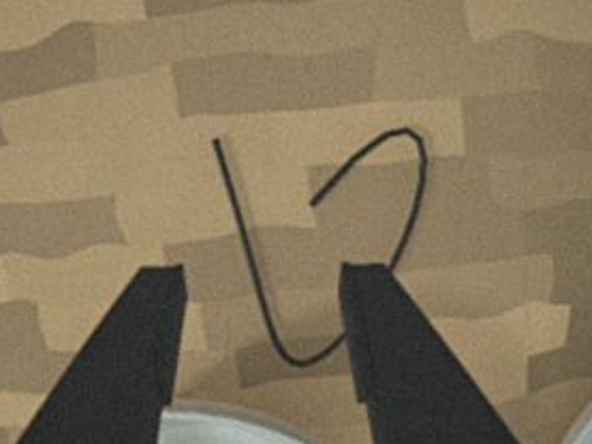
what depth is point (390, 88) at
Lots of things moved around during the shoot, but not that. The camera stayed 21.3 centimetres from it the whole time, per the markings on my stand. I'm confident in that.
21.3 centimetres.
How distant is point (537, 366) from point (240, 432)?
~16.8 centimetres.
